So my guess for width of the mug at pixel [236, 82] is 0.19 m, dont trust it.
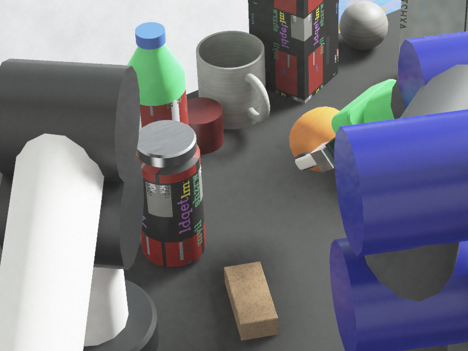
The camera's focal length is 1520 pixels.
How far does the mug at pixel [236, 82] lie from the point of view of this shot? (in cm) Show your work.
Real span ≈ 7.3 cm
Edge pixels: (198, 83), (265, 76)
Span in pixels = √((265 - 198)² + (83 - 76)²) = 67 px
Depth = focal length × real span / span in pixels = 1520 × 7.3 / 67 = 165.6 cm
